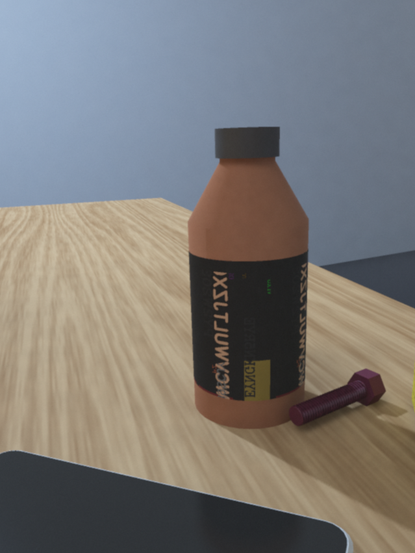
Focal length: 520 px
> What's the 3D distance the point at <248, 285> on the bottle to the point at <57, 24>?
about 3380mm
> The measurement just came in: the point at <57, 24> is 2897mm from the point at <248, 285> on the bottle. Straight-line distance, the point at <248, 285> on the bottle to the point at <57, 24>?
2897mm
